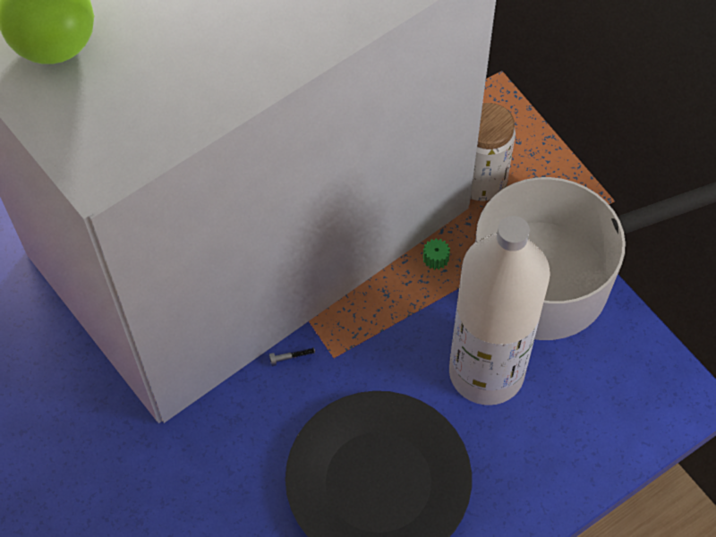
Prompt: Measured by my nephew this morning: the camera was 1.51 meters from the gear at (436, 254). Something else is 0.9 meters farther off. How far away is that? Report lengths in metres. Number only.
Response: 2.41

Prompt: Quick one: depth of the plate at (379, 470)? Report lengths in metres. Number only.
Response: 1.39

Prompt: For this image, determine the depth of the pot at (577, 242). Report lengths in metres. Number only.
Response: 1.54

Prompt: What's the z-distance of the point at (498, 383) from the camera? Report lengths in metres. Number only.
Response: 1.39

